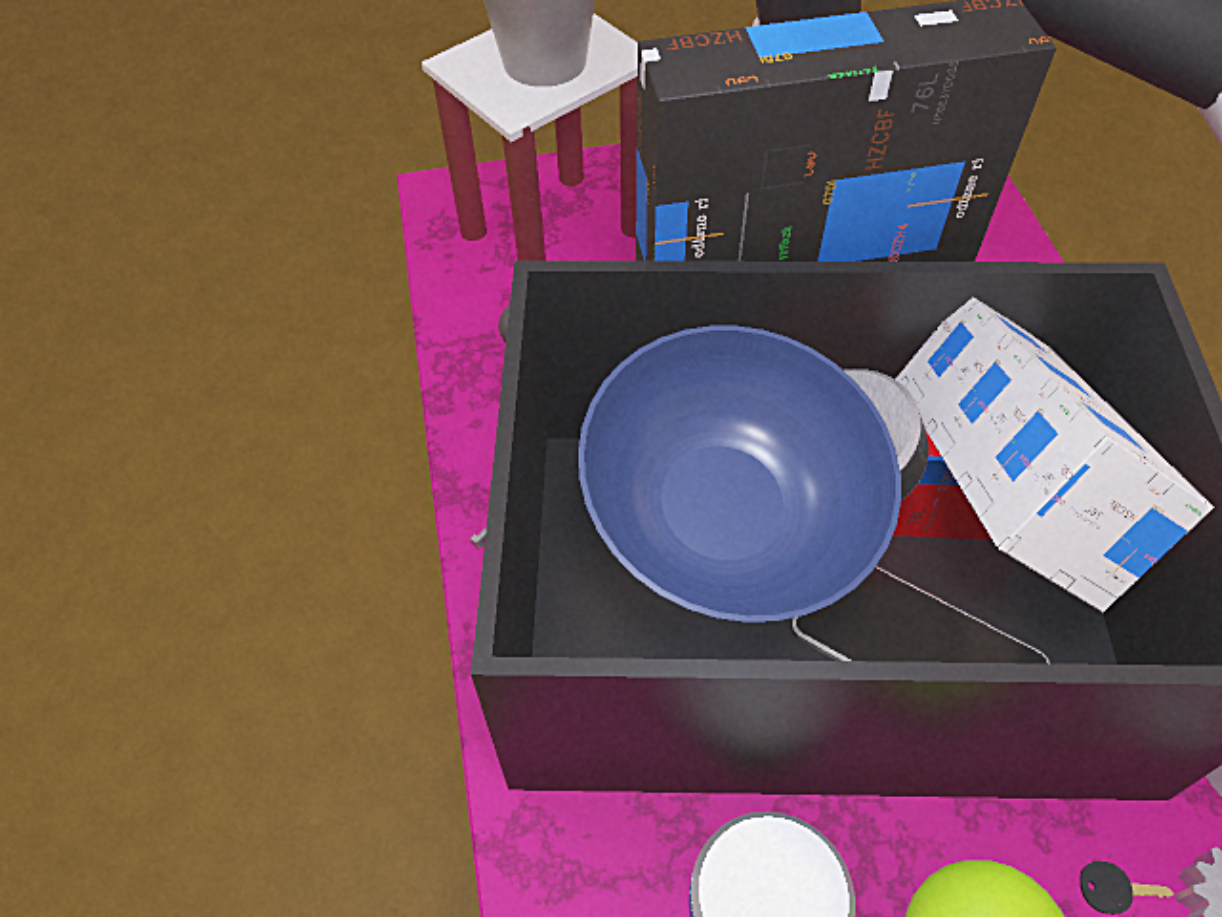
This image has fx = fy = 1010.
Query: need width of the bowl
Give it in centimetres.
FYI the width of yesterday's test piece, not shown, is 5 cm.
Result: Something like 16.4 cm.
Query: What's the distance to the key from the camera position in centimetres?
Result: About 55.1 cm from the camera.
